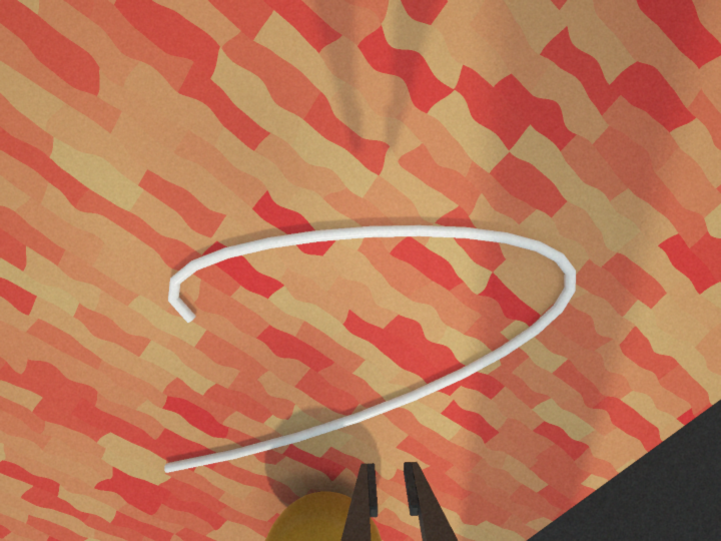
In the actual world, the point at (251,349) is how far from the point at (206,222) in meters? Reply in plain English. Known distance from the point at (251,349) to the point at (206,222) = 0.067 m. Straight-line distance, the point at (251,349) to the point at (206,222): 0.067 m.
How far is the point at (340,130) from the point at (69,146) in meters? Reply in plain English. A straight line from the point at (340,130) to the point at (69,146) would be 0.111 m long.
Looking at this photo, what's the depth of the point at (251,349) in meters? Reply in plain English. The point at (251,349) is at a depth of 0.197 m.
